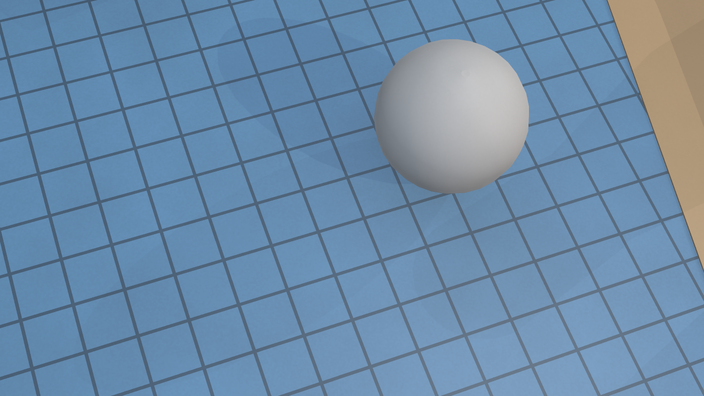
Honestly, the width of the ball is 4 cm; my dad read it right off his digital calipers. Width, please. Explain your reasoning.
Physical span = 4.0 cm (as stated)
Answer: 4.0 cm
